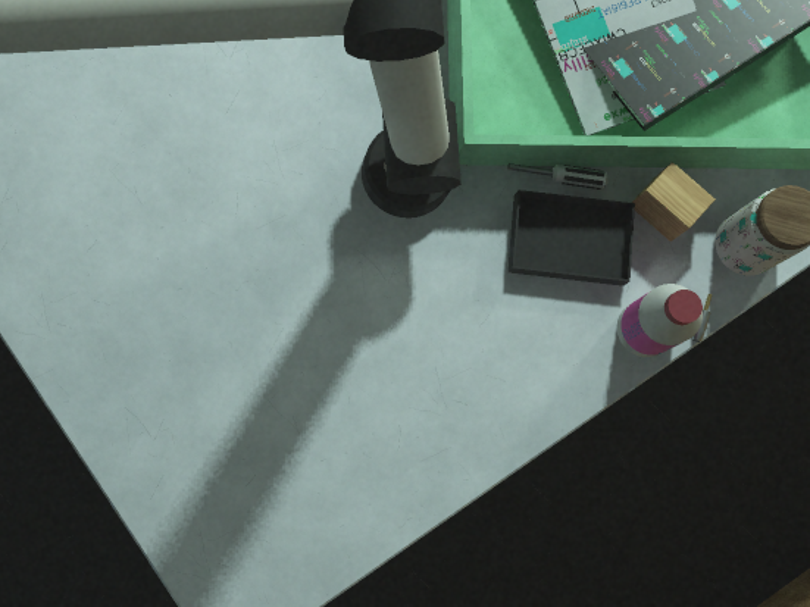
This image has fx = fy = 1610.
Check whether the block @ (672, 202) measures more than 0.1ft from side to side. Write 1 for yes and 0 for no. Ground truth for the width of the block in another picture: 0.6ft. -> 1
